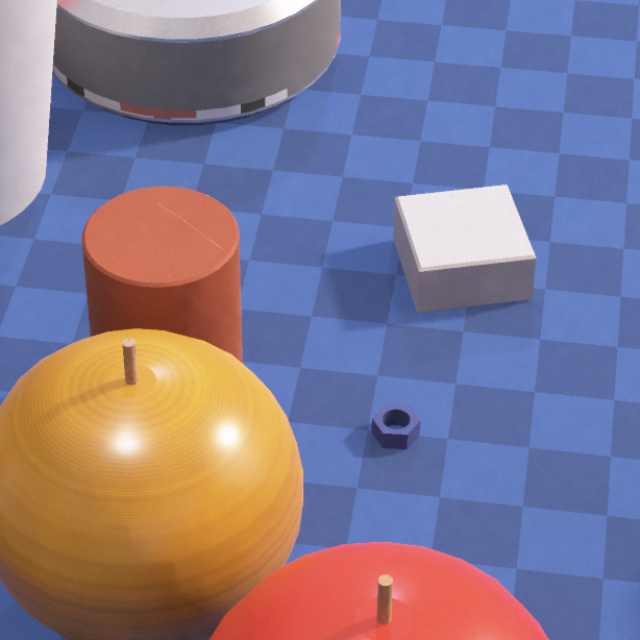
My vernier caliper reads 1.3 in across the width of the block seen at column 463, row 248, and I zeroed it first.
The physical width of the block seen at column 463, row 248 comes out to 1.3 in.
